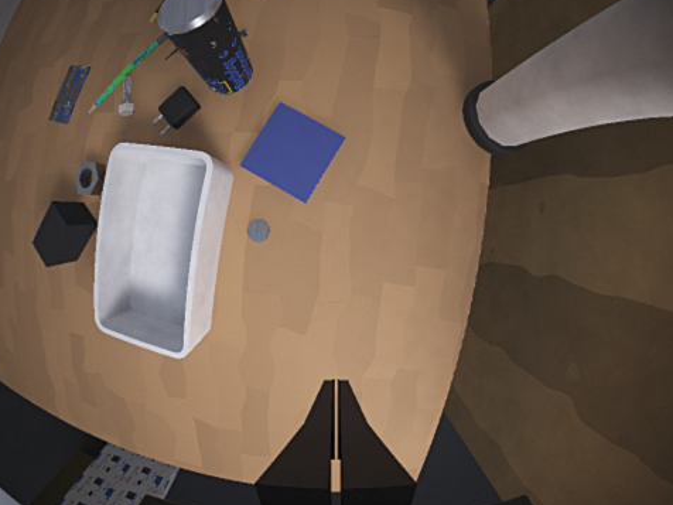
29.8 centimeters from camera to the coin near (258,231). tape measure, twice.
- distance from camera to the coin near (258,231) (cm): 29.8
